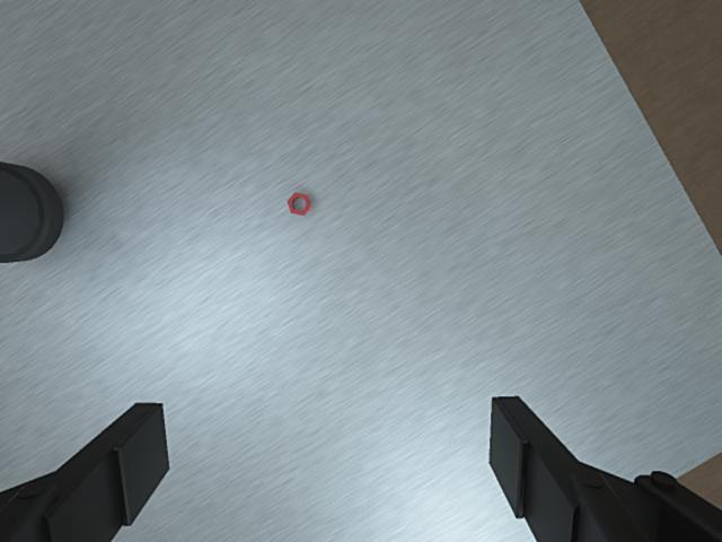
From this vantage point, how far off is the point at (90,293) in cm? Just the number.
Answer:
39.7
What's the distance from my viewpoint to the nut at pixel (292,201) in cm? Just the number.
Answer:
38.1
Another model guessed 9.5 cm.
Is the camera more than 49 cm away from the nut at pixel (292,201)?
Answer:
no
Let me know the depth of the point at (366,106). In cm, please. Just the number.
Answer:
38.1
